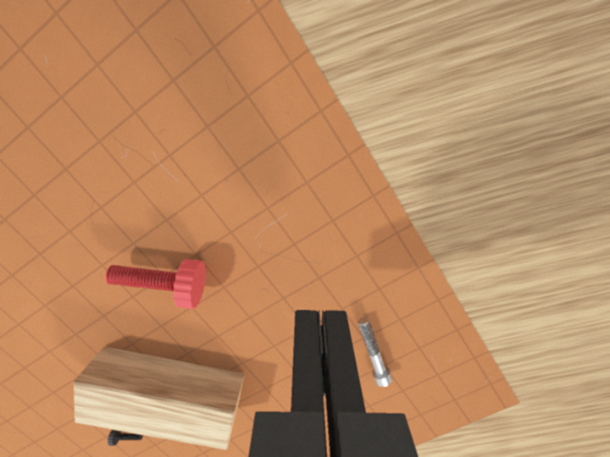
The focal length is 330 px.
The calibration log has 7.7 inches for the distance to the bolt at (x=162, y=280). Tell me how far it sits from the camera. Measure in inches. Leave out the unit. 7.7
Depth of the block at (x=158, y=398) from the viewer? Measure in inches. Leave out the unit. 8.2
